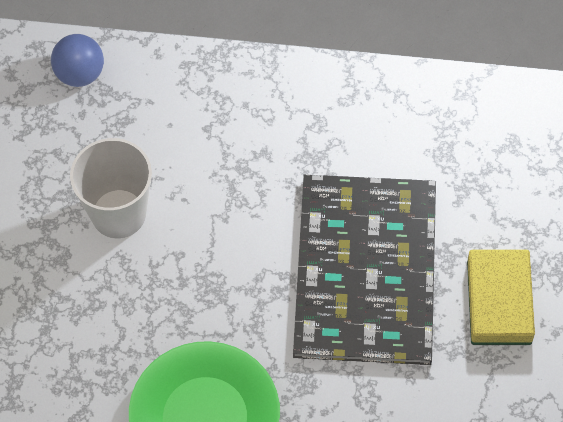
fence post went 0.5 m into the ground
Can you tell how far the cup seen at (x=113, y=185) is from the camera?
Around 1.92 m.
